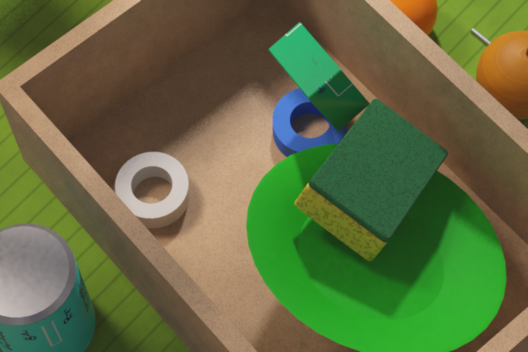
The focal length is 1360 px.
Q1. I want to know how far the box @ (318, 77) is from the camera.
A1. 96.7 centimeters

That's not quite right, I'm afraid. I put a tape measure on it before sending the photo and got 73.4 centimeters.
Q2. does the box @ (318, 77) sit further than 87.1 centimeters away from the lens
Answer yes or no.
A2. no

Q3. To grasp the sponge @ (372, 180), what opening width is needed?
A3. 5.1 centimeters

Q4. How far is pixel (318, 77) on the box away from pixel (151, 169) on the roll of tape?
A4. 12.6 centimeters

